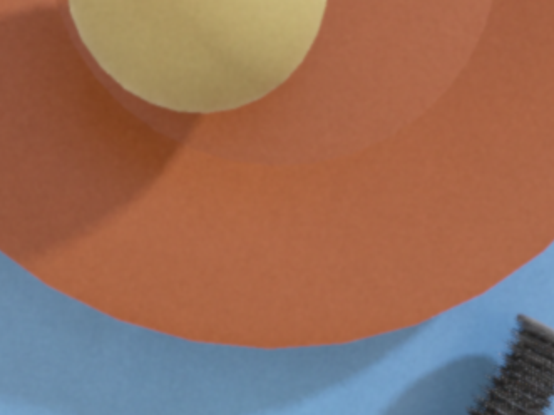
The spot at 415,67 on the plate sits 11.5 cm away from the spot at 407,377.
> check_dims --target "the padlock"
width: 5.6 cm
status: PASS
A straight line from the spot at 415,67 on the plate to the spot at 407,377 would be 11.5 cm long.
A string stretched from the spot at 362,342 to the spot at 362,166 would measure 6.5 cm.
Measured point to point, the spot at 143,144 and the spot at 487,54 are 13.1 cm apart.
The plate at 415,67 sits 26.5 cm from the camera.
